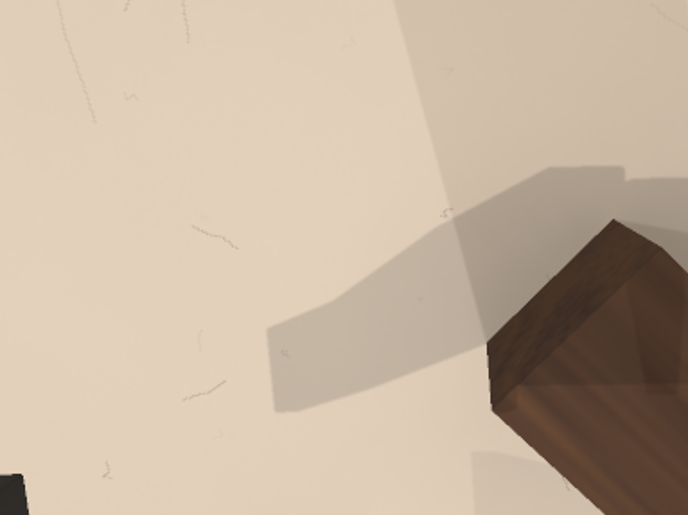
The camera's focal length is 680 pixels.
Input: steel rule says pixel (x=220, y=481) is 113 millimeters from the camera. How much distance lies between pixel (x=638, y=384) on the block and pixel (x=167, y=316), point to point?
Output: 70 millimeters.
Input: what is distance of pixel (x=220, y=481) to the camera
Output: 113 millimeters.
